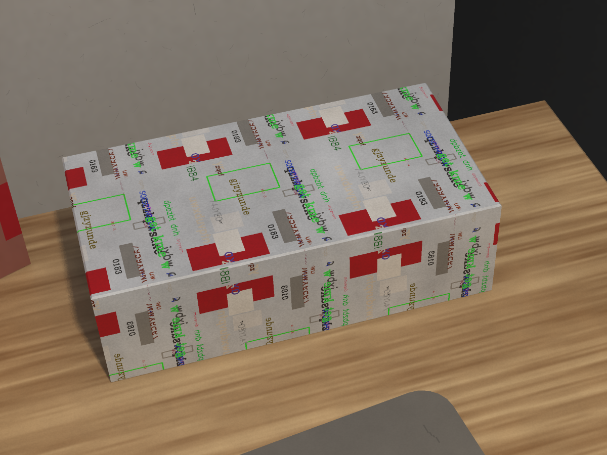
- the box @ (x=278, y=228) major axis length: 182 mm
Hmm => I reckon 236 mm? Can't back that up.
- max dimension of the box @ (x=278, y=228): 182 mm
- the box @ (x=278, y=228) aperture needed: 109 mm
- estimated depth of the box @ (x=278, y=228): 494 mm
